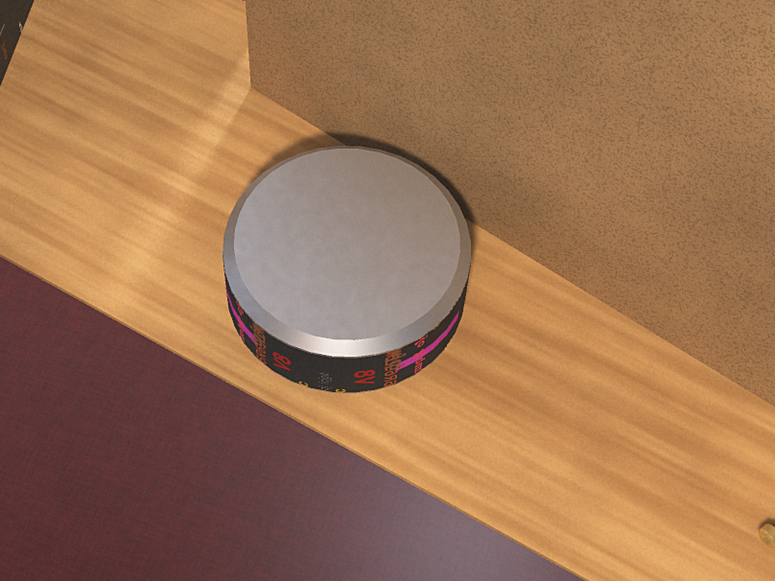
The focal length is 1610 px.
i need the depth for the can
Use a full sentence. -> Measured from the camera, the can is 541 mm away.
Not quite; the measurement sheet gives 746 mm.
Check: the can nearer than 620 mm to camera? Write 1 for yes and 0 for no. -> 0
